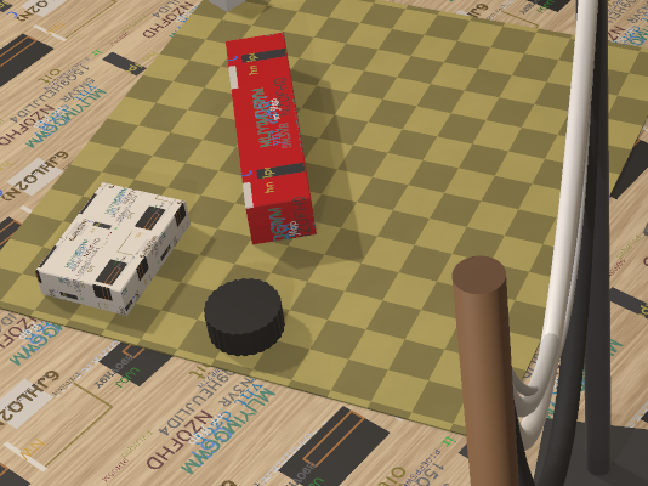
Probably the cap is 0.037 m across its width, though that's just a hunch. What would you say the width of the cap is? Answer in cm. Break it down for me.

Depth ≈ 116.6 cm
Endpoints: (207, 323), (282, 310)
Apparent span = √((282 − 207)² + (323 − 310)²) = 76 px
Focal length ≈ 1770 px
Real span = depth × apparent span / focal length = 116.6 × 76 / 1770 = 5.0 cm
